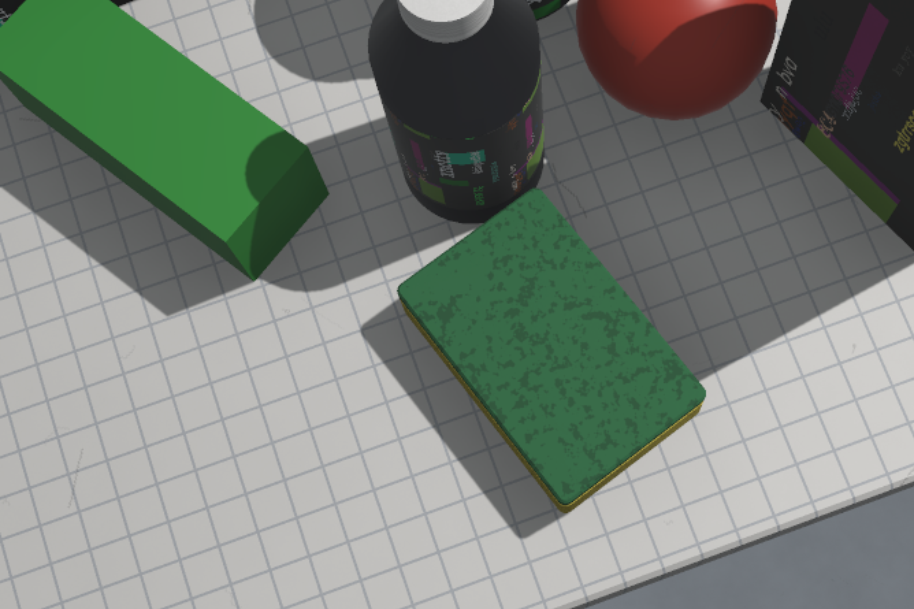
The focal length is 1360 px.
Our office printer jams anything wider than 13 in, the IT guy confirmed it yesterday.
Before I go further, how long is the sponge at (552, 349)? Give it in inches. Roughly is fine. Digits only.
4

